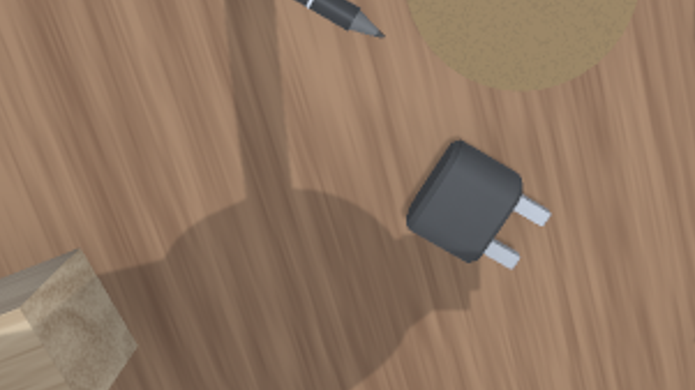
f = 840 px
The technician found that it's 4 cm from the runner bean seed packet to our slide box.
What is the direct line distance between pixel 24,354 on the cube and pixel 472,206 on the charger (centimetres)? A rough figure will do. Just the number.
17
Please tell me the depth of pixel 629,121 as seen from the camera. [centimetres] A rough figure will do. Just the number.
32
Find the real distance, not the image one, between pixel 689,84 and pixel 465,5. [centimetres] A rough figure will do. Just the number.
9
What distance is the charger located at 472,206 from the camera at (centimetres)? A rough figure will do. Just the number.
32
